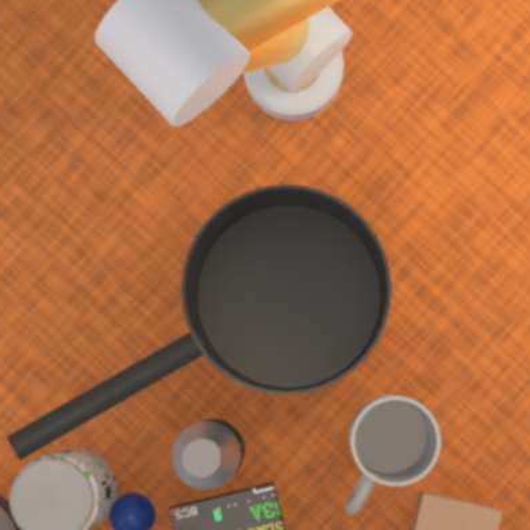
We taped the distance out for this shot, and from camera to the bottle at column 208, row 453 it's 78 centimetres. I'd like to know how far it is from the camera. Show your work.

Depth = 78.0 cm, as given
There's nothing to calculate: the depth is 78.0 cm.
